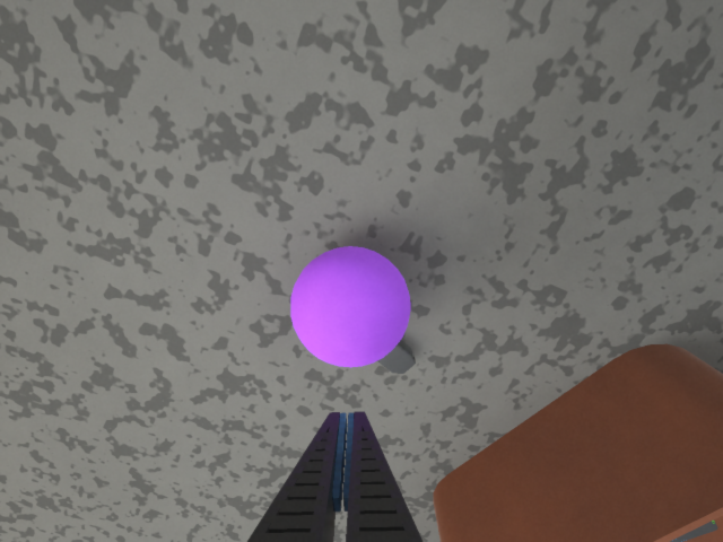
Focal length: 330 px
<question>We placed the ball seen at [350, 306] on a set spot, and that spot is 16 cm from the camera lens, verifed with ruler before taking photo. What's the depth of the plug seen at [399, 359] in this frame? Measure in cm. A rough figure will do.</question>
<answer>24</answer>
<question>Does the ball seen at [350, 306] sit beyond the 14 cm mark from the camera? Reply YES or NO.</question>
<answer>YES</answer>
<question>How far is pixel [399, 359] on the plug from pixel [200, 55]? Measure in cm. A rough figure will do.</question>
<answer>22</answer>
